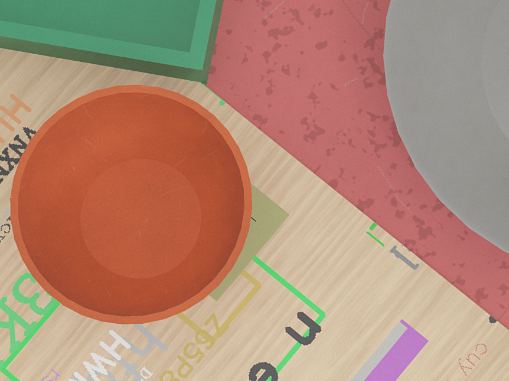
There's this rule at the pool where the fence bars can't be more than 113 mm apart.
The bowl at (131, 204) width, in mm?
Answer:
92
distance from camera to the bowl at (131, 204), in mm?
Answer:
795
